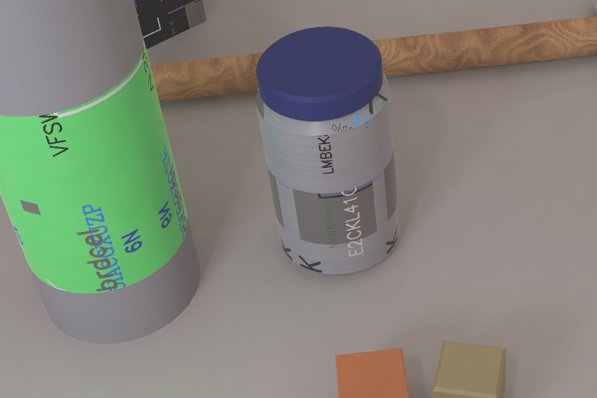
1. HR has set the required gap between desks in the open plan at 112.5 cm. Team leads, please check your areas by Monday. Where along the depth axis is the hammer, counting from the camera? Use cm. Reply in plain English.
The depth at the hammer is 71 cm.
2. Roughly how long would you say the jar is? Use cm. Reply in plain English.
Along its longest axis, the jar measures 13.3 cm.
